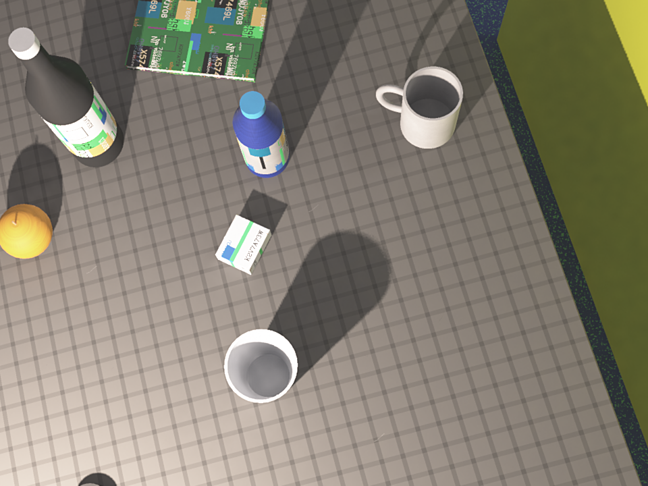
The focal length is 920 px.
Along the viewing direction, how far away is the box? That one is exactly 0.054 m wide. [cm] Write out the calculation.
Actual size = 5.4 cm, as given
Edges: (225, 235), (261, 253)
Size in the image = √((261 − 225)² + (253 − 235)²) = 40 px
Distance from the camera = focal length × actual size ÷ size in the image = 920 × 5.4 ÷ 40 = 124.2 cm
